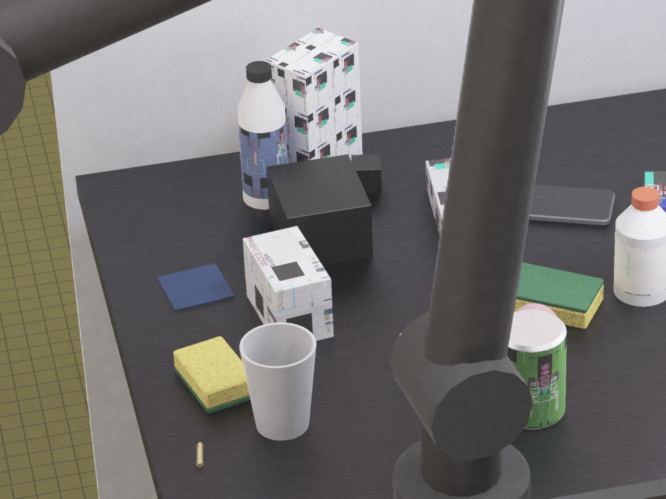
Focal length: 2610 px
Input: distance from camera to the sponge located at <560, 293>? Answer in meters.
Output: The camera is 2.9 meters from the sponge located at <560, 293>.
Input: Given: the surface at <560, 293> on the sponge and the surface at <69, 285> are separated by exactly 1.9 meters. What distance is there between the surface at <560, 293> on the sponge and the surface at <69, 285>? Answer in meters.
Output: 1.9 meters
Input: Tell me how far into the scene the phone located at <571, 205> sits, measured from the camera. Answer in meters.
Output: Depth: 3.1 meters.
